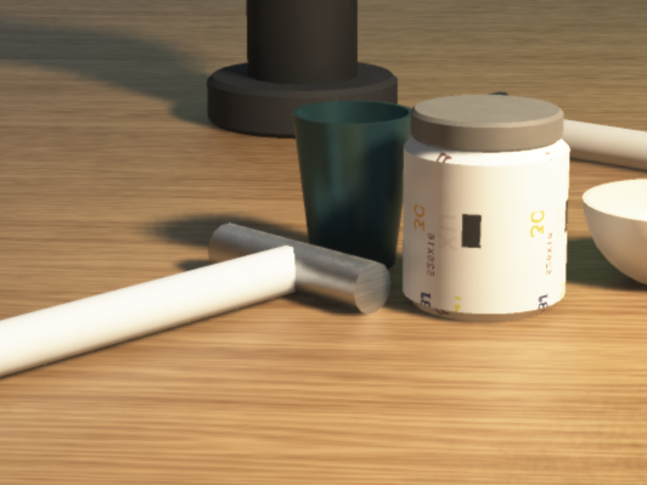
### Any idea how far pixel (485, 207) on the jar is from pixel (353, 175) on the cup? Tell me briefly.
approx 4.2 in

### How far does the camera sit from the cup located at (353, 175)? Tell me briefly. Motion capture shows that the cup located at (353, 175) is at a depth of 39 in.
From what you told me, 39 in.

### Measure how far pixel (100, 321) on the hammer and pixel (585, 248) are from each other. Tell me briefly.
It comes to 12.4 in.

